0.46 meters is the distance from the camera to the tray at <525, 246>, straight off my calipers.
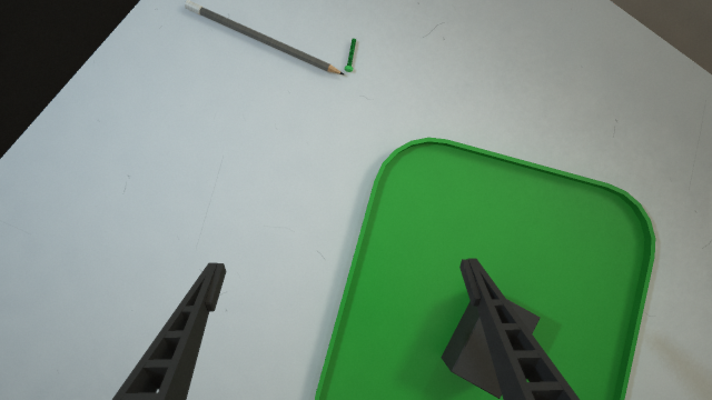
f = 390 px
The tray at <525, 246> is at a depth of 0.46 meters.
